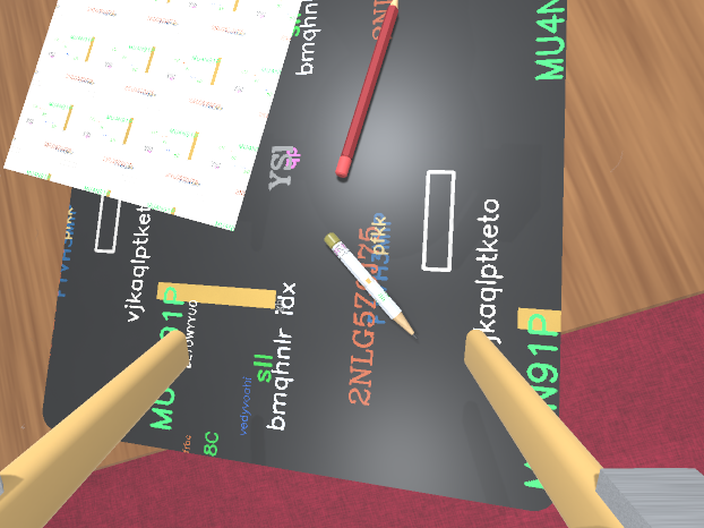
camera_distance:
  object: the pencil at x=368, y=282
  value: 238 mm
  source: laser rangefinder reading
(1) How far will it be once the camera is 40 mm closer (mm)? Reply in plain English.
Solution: Going by the figure you gave, it's 198 mm.
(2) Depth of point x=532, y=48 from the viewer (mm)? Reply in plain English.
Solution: The camera is 242 mm from point x=532, y=48.
